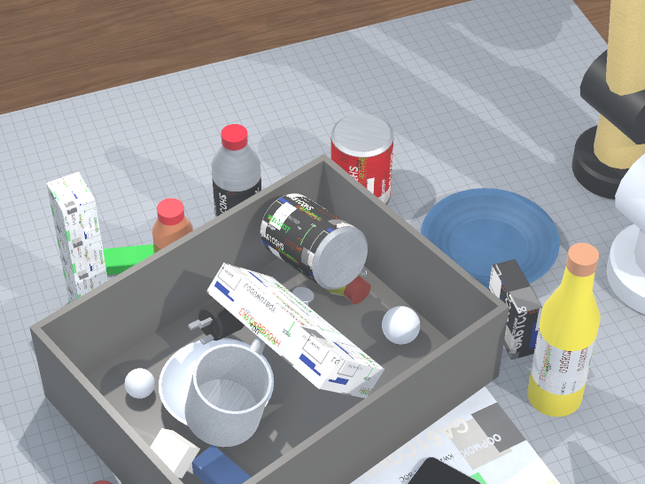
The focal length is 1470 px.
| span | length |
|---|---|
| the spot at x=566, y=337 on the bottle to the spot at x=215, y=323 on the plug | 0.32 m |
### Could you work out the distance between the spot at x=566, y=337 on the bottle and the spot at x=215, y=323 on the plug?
The answer is 0.32 m.

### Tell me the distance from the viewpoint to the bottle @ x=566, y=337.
The depth is 1.26 m.

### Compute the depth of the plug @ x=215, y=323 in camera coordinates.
That's 1.35 m.

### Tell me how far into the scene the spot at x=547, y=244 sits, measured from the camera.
Depth: 1.47 m.

